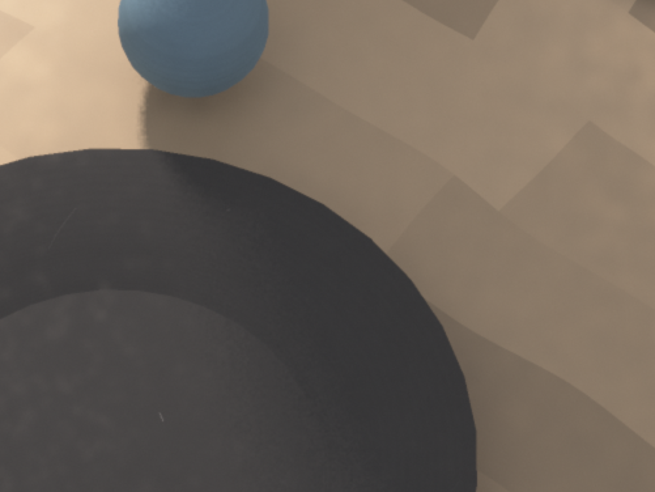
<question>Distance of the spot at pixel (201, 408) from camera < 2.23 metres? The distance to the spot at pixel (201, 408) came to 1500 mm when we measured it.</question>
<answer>Yes.</answer>
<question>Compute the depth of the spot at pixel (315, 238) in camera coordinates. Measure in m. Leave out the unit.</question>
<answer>1.52</answer>
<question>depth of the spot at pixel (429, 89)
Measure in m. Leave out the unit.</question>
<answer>1.56</answer>
